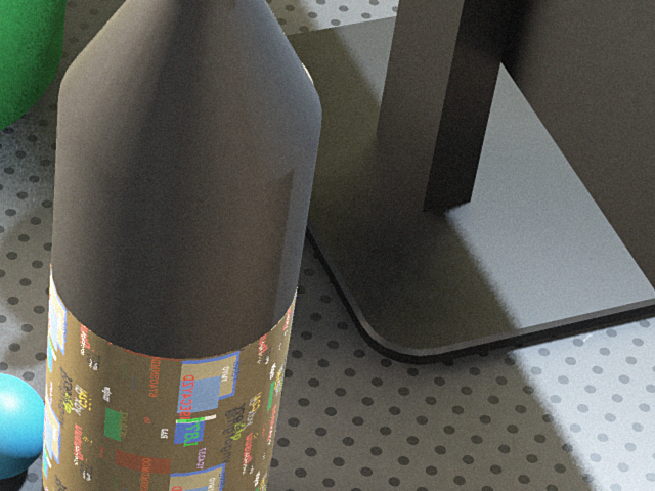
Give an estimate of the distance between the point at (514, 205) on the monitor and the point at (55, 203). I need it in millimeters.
345 mm

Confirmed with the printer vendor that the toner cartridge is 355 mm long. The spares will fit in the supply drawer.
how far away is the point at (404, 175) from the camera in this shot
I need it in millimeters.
1079 mm

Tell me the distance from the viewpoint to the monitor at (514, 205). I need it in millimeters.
1079 mm

